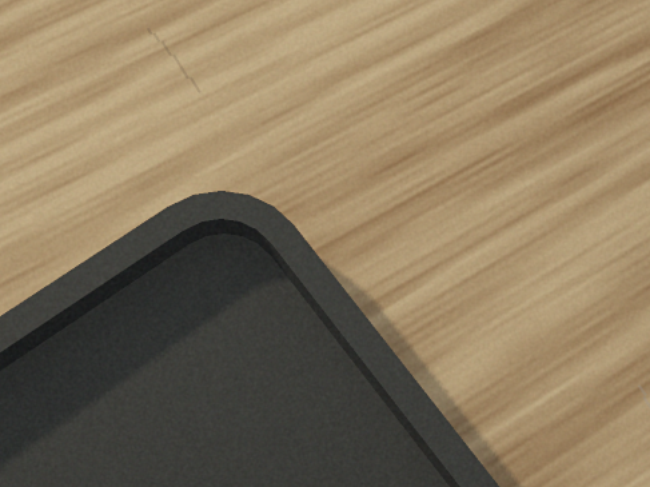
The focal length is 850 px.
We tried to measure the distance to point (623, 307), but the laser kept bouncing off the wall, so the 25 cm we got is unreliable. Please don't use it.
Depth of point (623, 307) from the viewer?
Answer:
~20.7 cm
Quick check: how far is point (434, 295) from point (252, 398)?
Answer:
~5 cm
